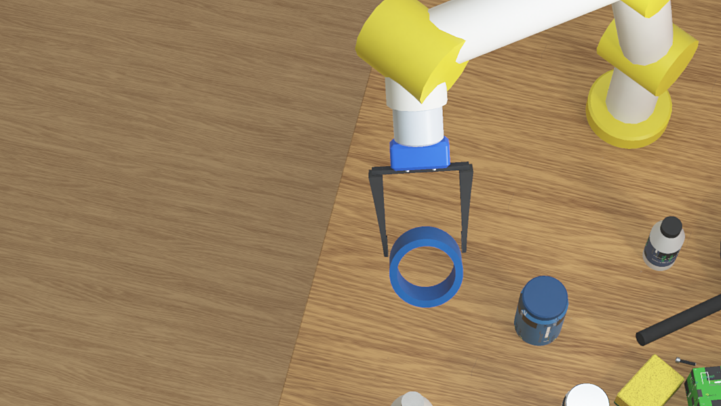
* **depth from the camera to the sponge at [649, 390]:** 2.2m
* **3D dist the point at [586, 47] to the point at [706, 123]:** 0.2m
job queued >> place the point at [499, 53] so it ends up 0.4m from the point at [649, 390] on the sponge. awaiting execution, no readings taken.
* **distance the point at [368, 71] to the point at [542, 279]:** 1.1m
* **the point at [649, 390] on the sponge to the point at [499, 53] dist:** 0.6m
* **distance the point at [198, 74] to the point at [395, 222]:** 1m
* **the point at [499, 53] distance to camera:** 2.4m
